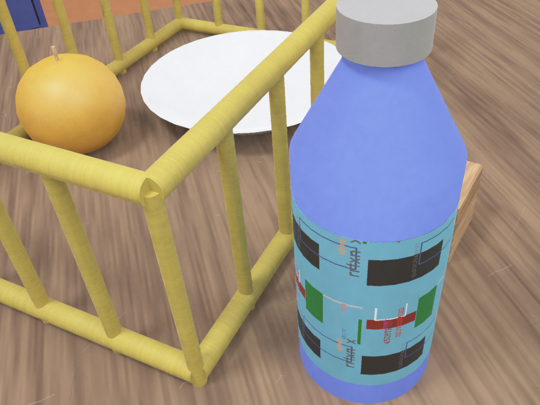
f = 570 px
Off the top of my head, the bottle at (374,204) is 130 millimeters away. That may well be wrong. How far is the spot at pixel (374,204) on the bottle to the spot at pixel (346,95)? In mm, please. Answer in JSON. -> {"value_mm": 35}
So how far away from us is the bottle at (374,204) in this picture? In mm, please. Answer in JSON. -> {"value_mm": 178}
